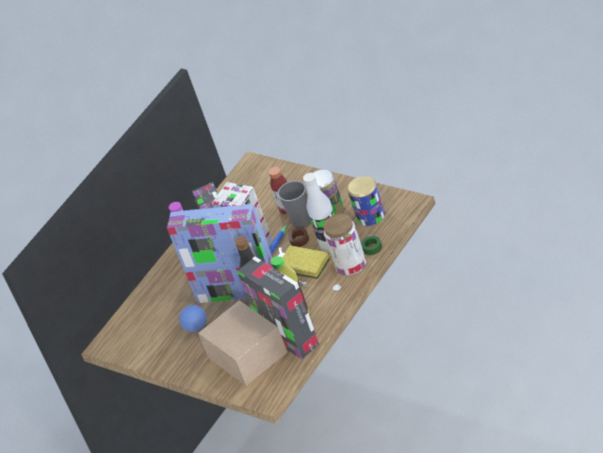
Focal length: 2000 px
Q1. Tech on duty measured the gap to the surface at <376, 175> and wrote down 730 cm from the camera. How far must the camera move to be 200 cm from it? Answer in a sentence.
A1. Going by the figure you gave, it's 530 cm.

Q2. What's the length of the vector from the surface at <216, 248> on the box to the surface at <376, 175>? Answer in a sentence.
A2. I get 182 cm.

